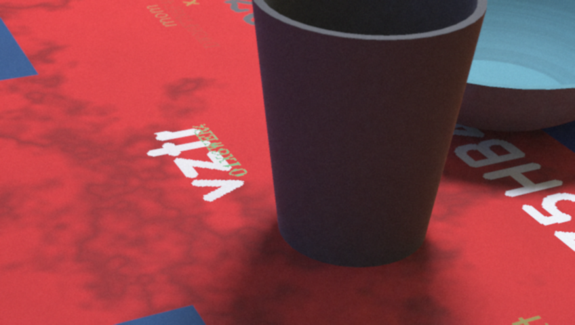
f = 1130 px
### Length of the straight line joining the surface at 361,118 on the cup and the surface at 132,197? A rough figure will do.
approximately 0.11 metres

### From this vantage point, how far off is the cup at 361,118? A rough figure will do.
approximately 0.35 metres

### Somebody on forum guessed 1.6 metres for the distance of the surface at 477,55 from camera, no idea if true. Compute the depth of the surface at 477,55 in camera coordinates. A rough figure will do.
approximately 0.54 metres

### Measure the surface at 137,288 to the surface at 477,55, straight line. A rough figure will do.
approximately 0.23 metres

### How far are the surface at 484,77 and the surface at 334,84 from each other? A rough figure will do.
approximately 0.19 metres

